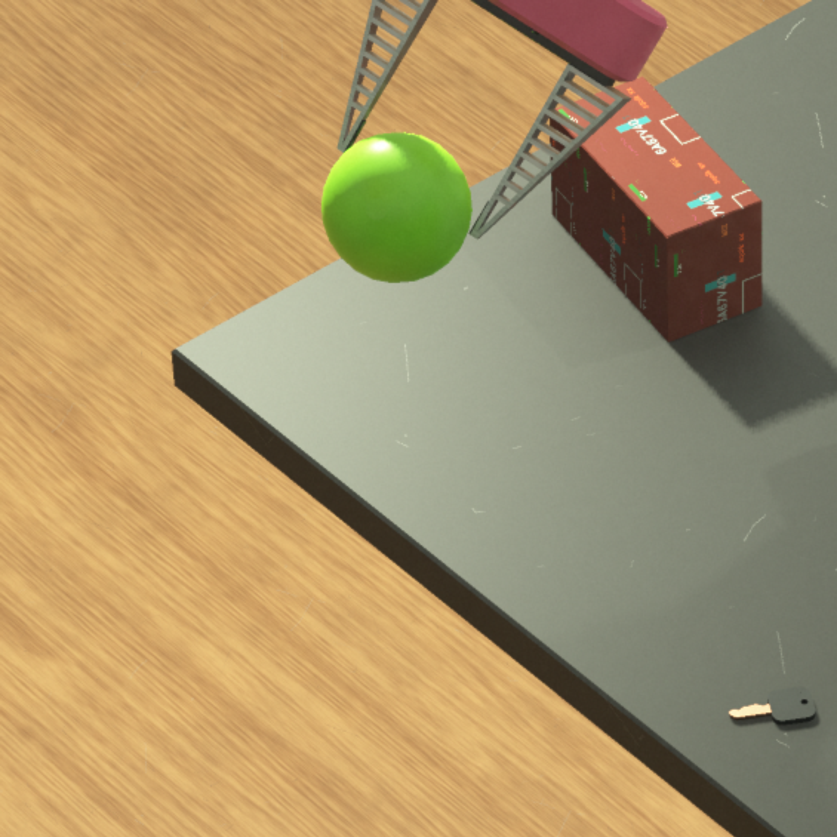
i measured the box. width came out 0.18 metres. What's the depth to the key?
Around 3.93 metres
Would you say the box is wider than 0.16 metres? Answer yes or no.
Yes
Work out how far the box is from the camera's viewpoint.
Around 4.17 metres
